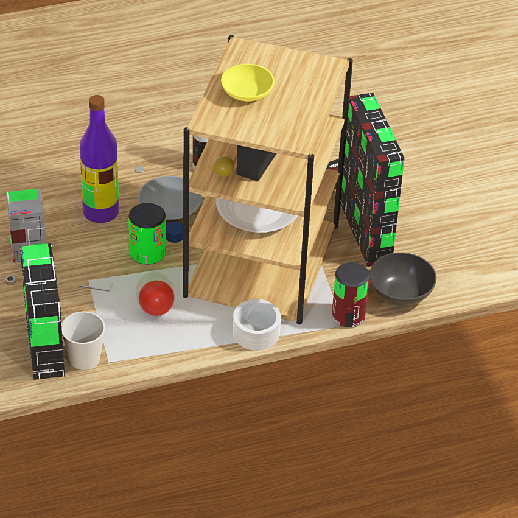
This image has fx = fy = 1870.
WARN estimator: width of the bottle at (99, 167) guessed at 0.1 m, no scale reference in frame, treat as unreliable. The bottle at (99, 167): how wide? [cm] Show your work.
Distance from the camera ≈ 377.5 cm
Edges: (80, 159), (117, 158)
Span in the image = sqrt((117 - 80)^2 + (159 - 158)^2) = 37 px
Real span = distance from the camera * span in the image / focal length = 377.5 * 37 / 1870 = 7.5 cm
